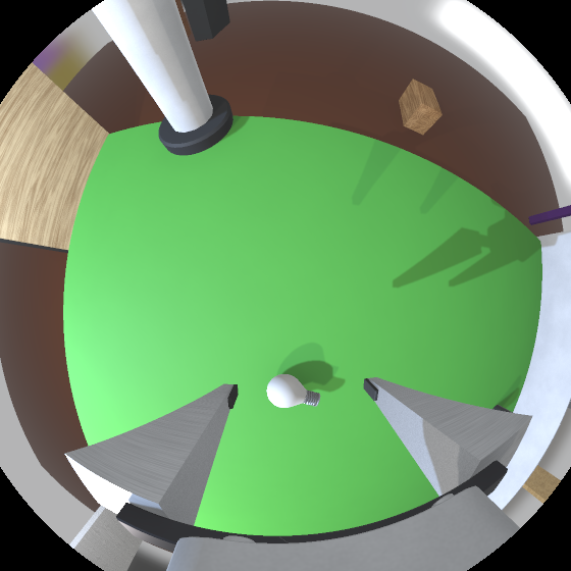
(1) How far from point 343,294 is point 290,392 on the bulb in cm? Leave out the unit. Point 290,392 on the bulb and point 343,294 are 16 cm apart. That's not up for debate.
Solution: 16
